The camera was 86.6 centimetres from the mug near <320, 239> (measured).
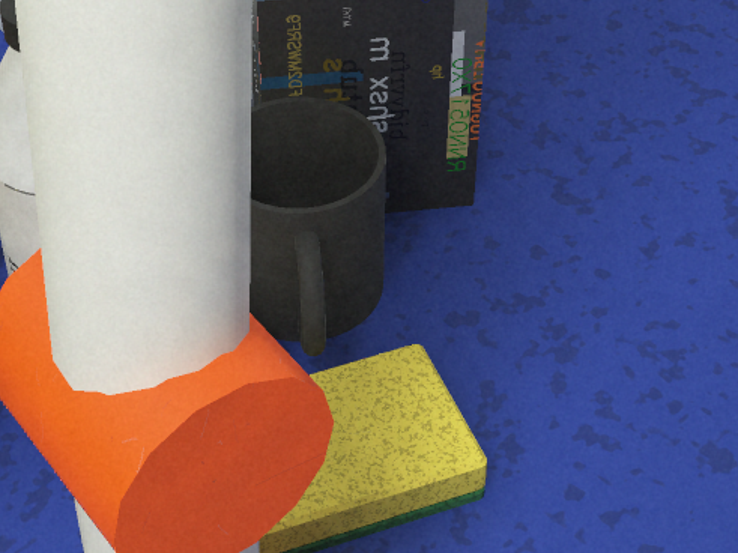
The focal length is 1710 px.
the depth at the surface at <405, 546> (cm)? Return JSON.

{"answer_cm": 82.7}

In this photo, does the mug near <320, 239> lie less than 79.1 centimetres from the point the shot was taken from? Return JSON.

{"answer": false}

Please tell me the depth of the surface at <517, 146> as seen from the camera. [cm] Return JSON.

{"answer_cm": 103.1}

